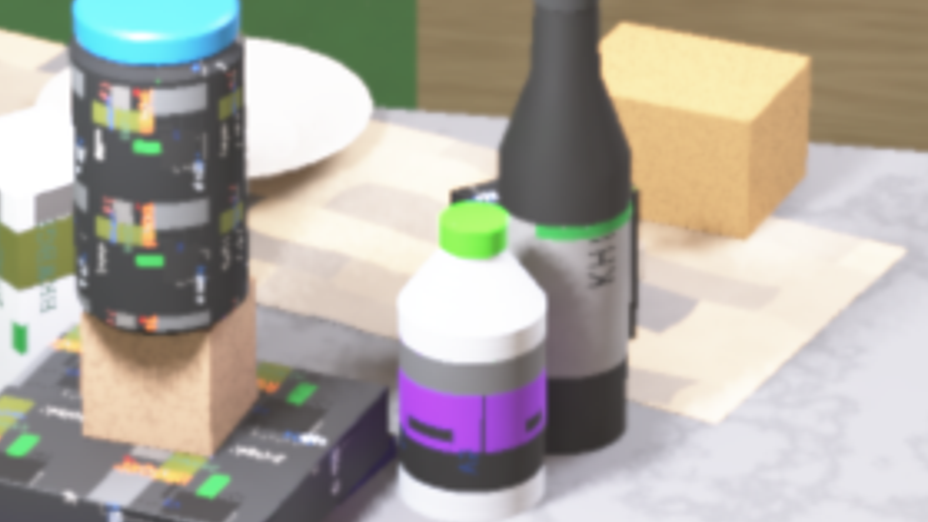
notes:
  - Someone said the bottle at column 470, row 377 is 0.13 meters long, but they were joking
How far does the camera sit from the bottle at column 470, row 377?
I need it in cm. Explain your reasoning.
True size ≈ 14.2 cm
Opposite edges: (472, 204), (472, 520)
Apparent size = 520 - 204 = 316 px
Focal length ≈ 6110 px
Depth = focal length * true size / apparent size = 6110 * 14.2 / 316 = 274.6 cm
